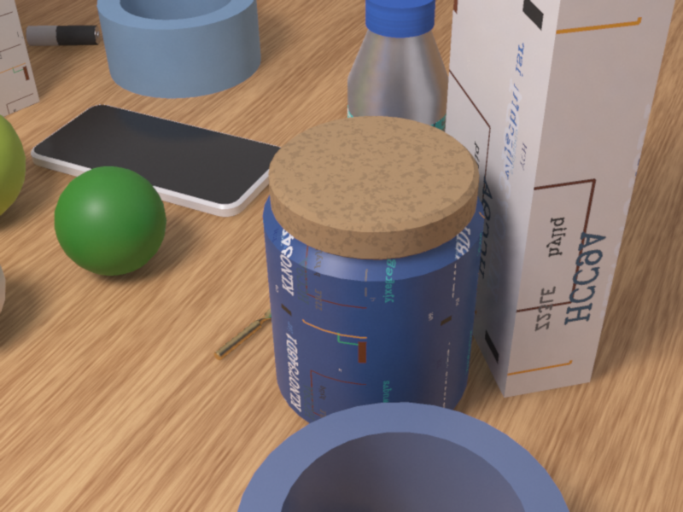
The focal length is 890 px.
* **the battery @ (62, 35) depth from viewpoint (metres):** 0.642
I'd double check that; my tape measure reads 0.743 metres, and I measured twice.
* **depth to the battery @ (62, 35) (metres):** 0.743
